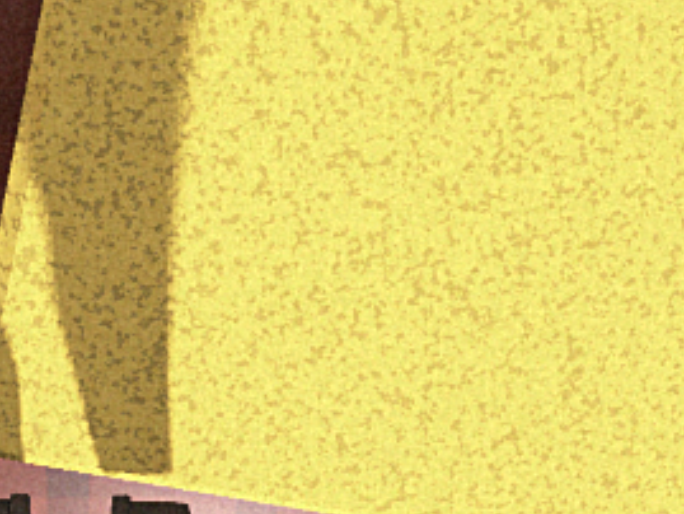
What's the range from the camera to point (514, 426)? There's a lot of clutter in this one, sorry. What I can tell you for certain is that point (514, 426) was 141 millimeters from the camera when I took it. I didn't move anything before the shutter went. 141 millimeters
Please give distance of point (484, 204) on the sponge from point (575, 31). 20 millimeters
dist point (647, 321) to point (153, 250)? 53 millimeters
